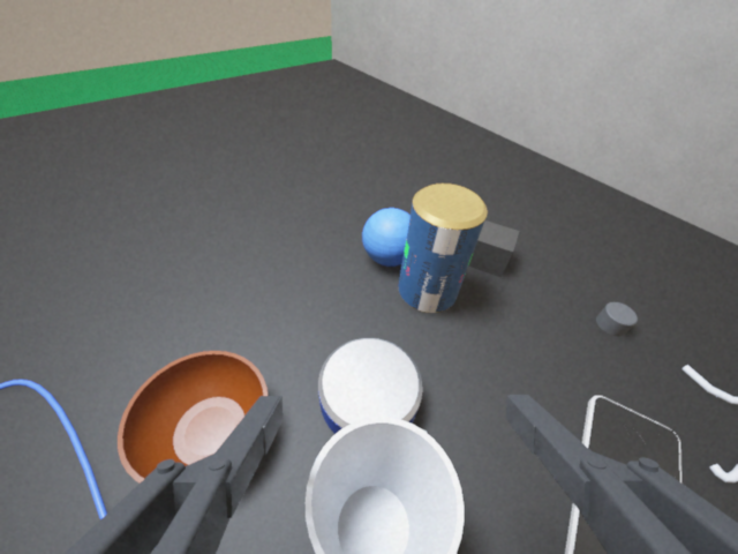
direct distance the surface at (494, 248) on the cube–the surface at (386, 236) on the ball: 126 millimeters.
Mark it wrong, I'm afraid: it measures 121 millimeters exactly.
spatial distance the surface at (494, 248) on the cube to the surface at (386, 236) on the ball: 121 millimeters.
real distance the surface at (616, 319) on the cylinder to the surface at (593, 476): 311 millimeters.
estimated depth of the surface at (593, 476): 94 millimeters.
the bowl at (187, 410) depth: 278 millimeters.
